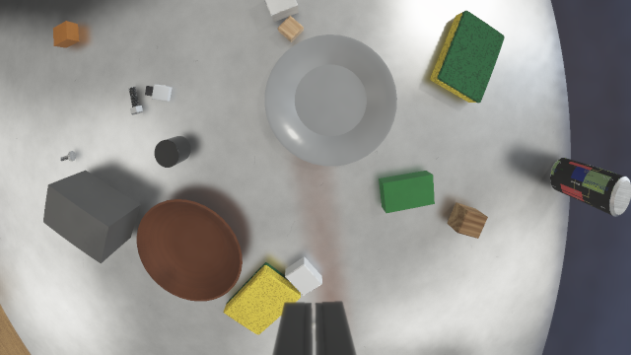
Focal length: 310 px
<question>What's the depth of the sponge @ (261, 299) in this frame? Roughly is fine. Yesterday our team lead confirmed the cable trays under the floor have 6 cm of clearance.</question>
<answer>39 cm or so.</answer>
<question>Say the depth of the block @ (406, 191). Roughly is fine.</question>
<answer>Its depth is about 36 cm.</answer>
